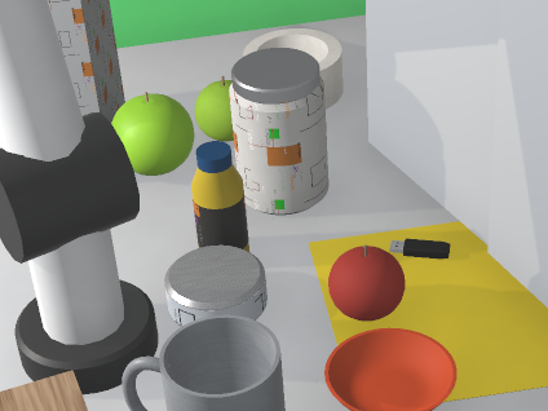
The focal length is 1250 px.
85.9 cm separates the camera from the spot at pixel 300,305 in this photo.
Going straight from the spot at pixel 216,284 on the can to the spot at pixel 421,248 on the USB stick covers 15.3 cm.
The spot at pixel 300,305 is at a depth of 85.9 cm.
